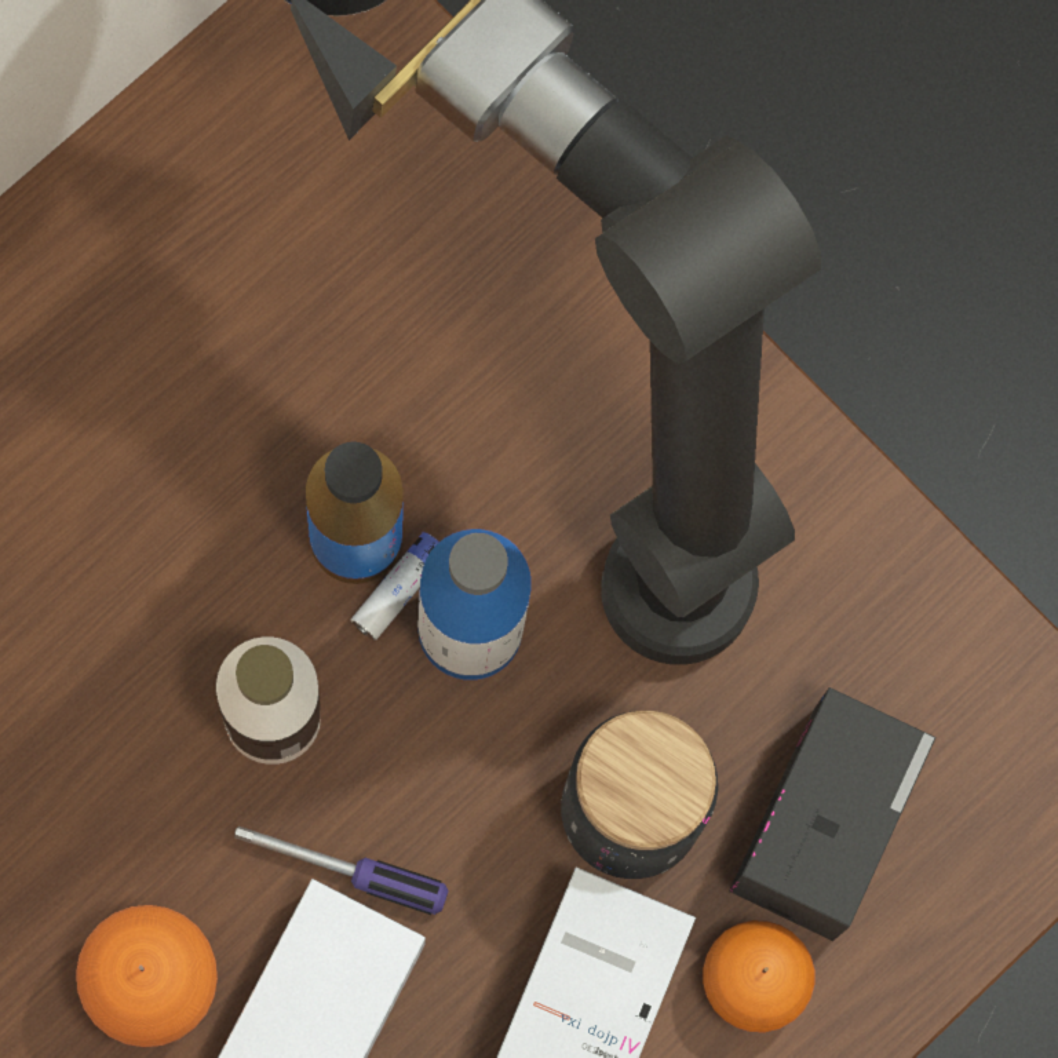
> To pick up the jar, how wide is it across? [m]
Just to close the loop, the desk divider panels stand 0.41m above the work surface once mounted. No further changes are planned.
0.08m
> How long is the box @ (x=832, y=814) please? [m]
0.12m
